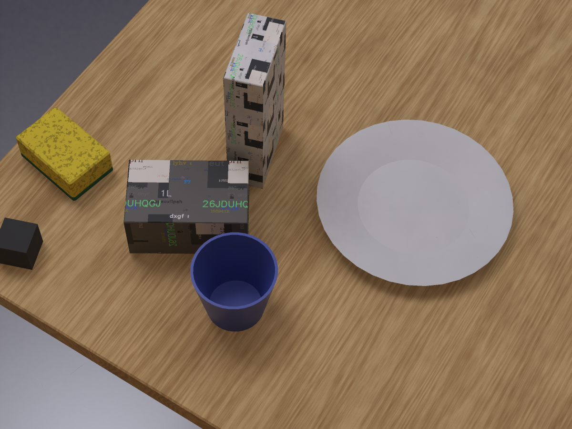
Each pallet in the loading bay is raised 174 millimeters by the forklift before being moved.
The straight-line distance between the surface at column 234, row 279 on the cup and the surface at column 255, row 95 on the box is 208 millimeters.
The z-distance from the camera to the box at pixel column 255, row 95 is 1137 millimeters.
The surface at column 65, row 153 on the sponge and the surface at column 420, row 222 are 406 millimeters apart.
